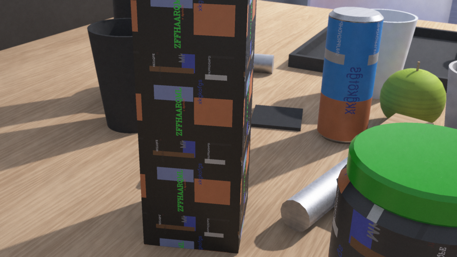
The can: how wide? about 5.2 cm
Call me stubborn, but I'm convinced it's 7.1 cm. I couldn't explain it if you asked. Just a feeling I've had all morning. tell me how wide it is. about 5.2 cm
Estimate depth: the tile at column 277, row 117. about 60 cm
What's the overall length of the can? about 13.9 cm
